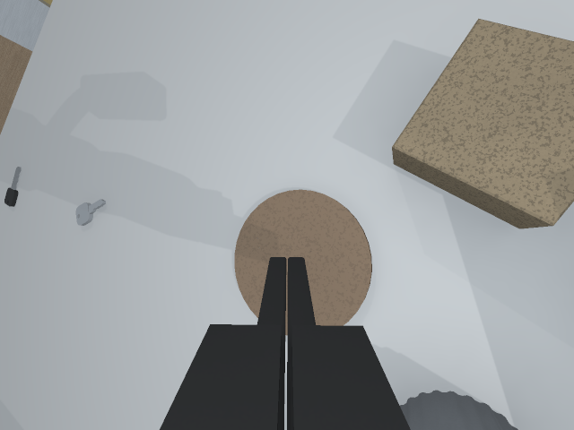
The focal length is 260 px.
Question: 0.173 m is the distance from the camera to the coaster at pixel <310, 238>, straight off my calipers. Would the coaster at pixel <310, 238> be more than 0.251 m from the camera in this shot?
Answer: no

